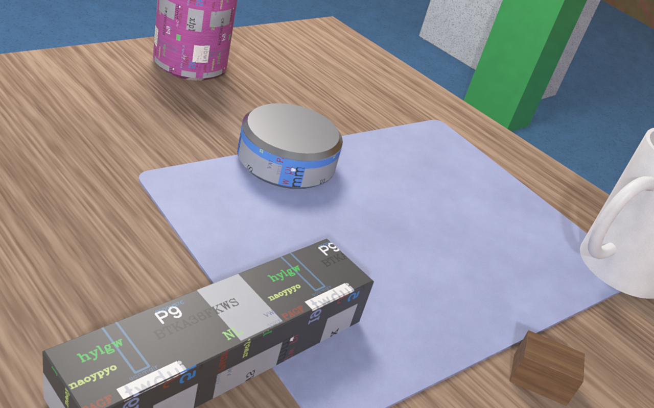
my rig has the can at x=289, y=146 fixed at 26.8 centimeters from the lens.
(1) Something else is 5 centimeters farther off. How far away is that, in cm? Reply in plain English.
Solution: Going by the figure you gave, it's 31.8 centimeters.
